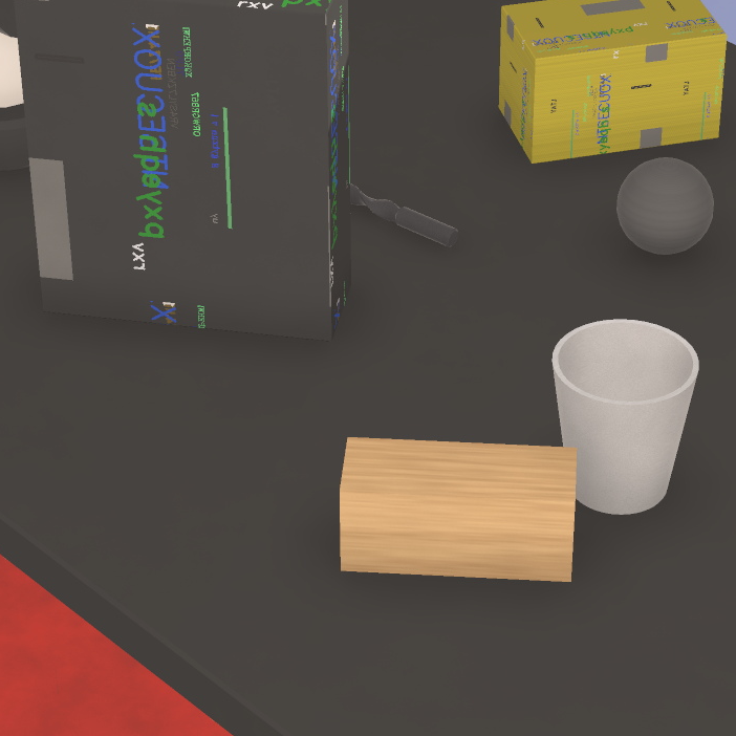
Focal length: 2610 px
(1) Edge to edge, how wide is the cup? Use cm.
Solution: 7 centimeters
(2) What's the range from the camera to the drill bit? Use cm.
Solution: 155 centimeters
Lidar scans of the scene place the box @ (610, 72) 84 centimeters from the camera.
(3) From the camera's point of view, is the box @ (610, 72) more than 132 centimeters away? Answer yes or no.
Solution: no
